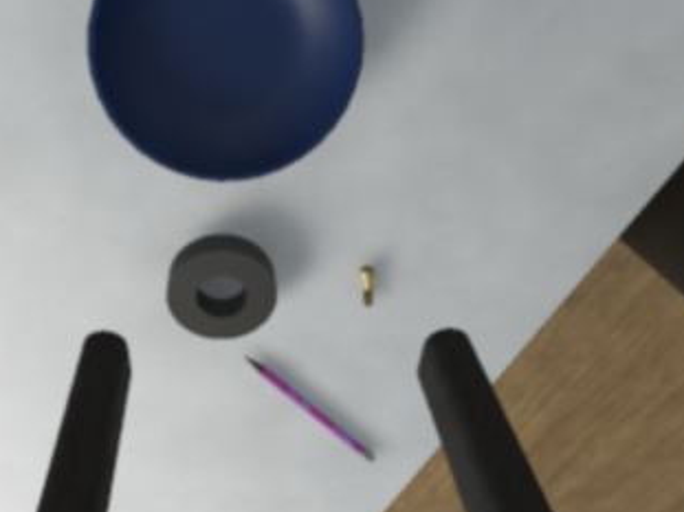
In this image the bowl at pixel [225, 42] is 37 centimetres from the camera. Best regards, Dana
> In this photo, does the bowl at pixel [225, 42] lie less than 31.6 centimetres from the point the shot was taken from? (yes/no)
No.
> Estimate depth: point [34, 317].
46.9 centimetres.
